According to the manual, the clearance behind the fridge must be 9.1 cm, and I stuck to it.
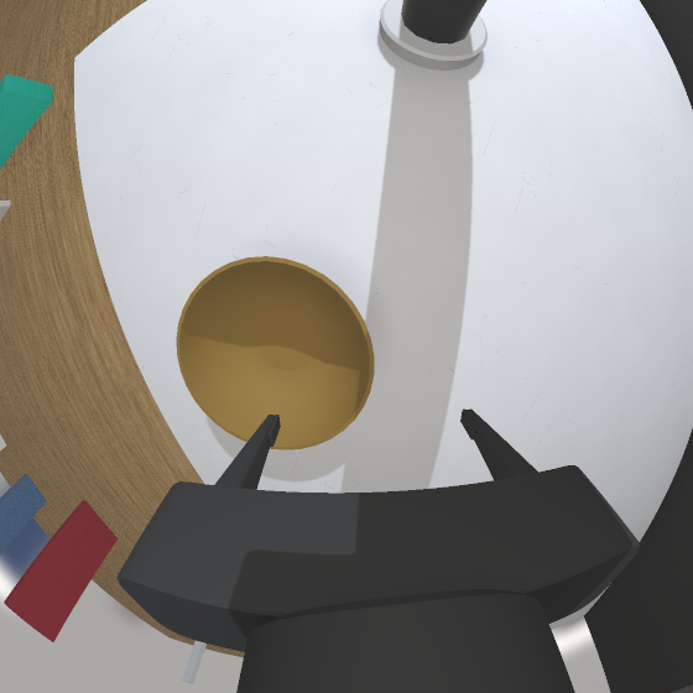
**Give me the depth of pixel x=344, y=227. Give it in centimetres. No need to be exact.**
Approximately 22 cm.

